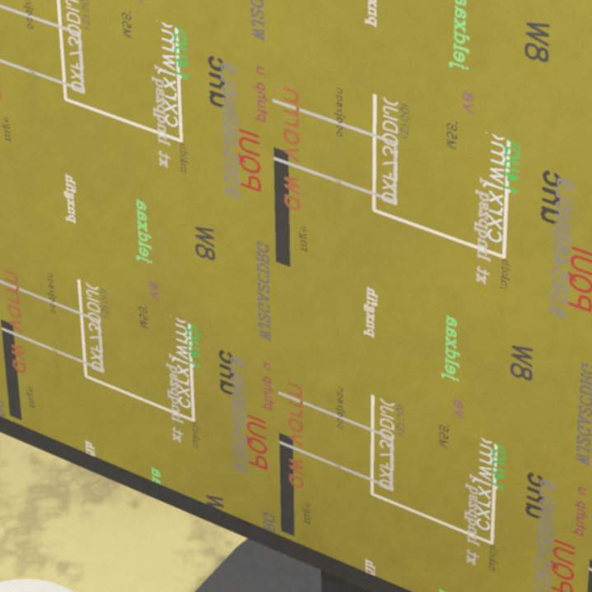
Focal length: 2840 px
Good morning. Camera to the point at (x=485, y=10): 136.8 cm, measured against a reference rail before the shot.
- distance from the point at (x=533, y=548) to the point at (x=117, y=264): 28.6 cm
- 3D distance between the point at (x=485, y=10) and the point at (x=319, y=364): 28 cm
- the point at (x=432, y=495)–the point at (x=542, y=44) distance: 32 cm
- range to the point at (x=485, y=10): 136.8 cm
